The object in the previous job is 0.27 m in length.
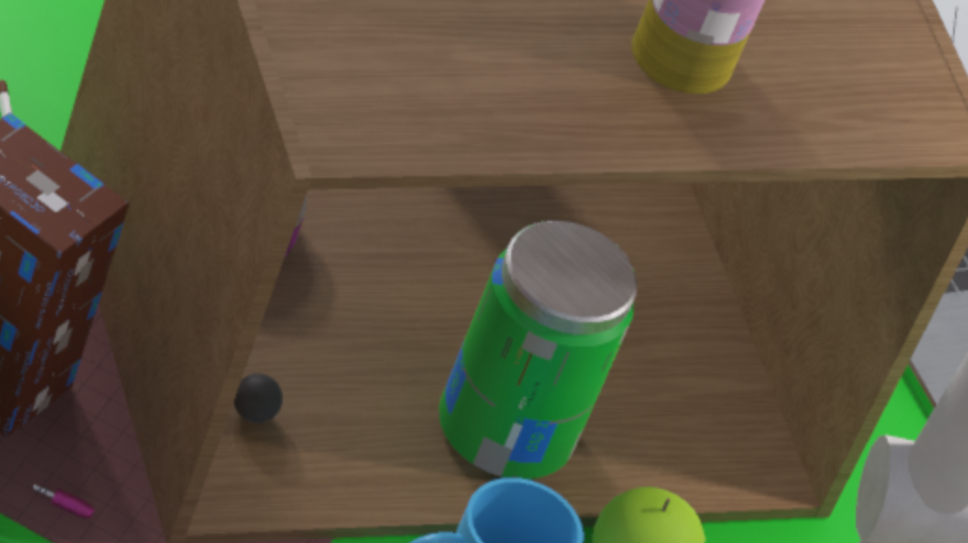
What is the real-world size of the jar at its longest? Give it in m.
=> ~0.16 m
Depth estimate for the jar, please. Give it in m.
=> ~2.68 m
